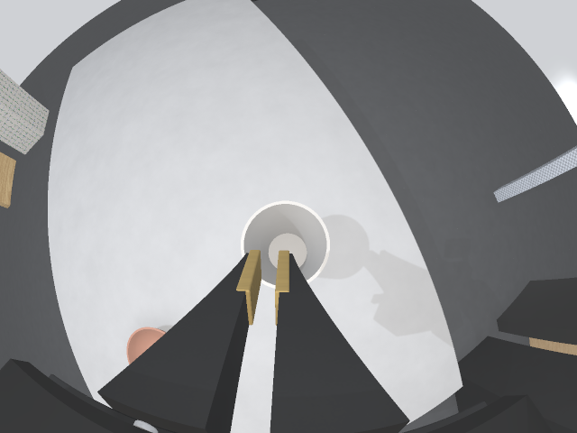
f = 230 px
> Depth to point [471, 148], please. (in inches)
The camera is 40 in from point [471, 148].
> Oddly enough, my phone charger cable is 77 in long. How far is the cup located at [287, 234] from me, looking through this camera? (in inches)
Around 12.1 in.
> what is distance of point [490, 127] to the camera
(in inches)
Roughly 41.6 in from the viewpoint.
